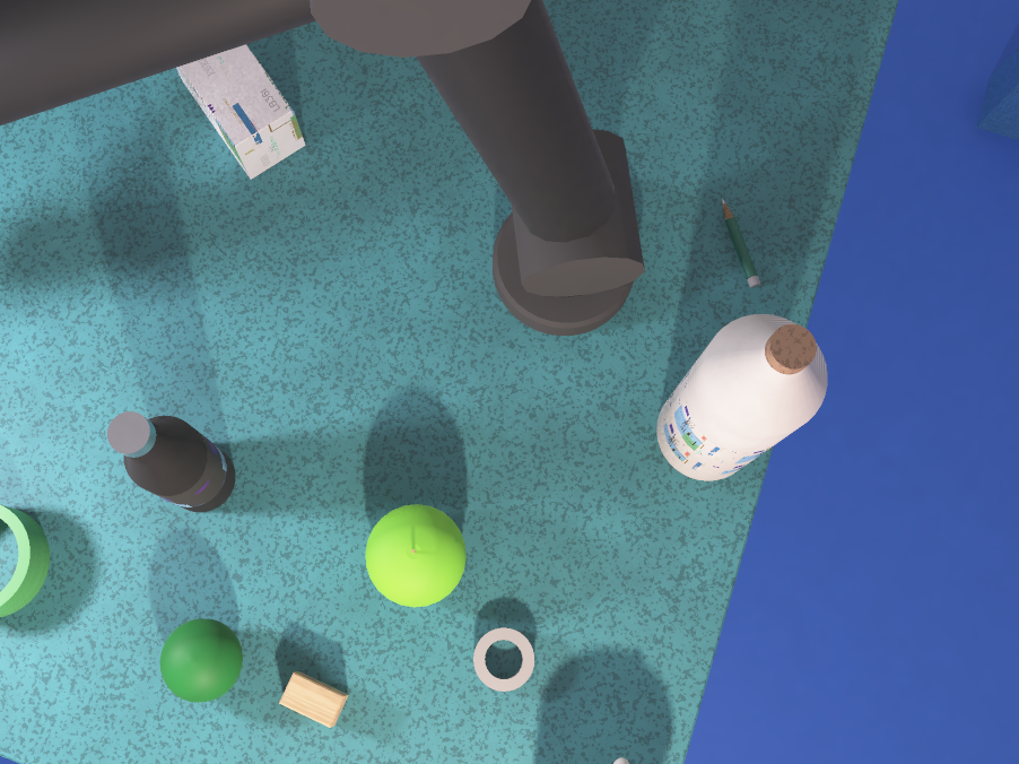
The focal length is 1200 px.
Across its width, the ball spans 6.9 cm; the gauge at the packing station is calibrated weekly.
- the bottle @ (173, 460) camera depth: 97.6 cm
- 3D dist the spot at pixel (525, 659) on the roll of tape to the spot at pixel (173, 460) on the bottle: 36.7 cm
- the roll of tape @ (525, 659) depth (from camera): 108.7 cm
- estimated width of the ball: 6.9 cm
